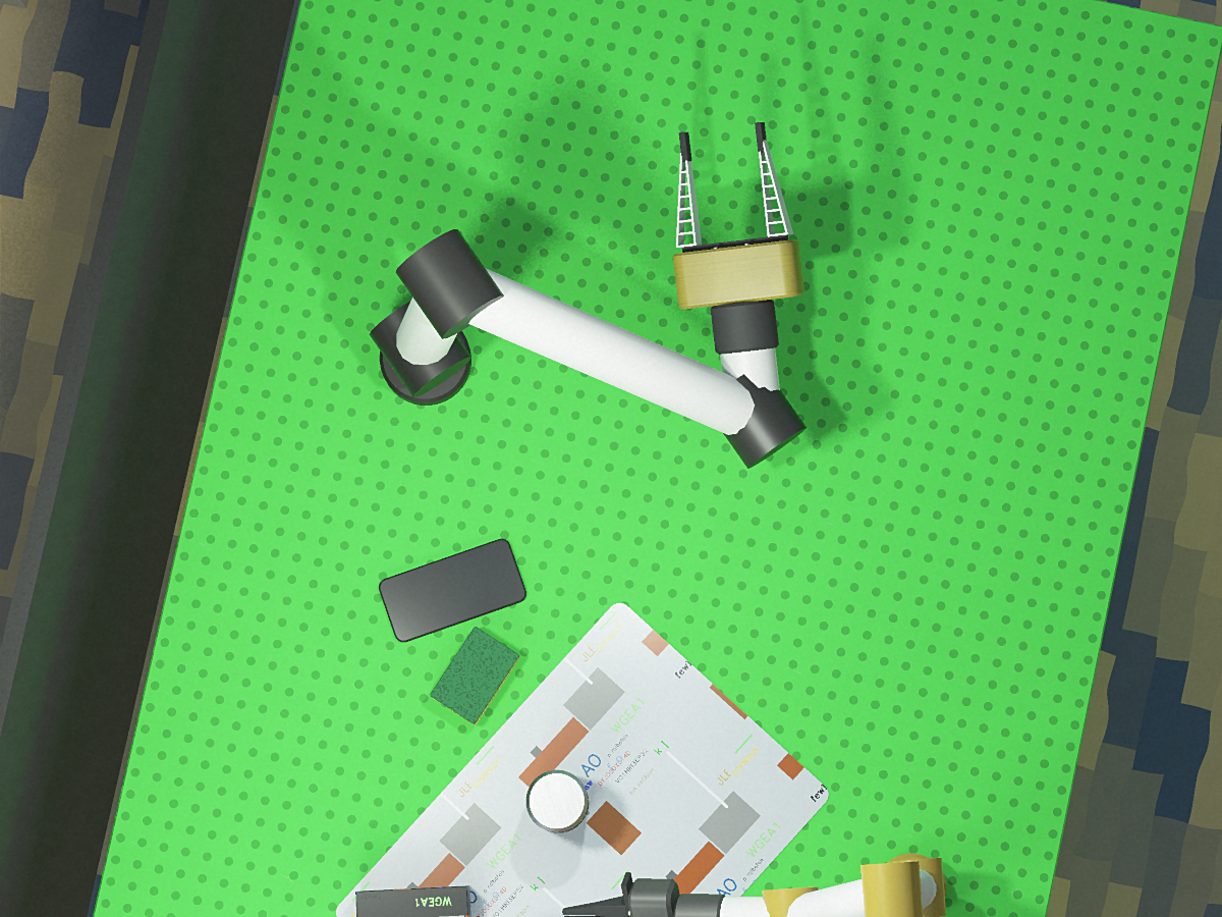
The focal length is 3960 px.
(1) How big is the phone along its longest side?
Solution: 0.15 meters
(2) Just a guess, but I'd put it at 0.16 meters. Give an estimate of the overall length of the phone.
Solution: 0.15 meters
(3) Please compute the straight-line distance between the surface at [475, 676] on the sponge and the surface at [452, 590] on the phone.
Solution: 0.1 meters
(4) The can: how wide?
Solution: 0.07 meters
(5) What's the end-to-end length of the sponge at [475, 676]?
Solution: 0.09 meters
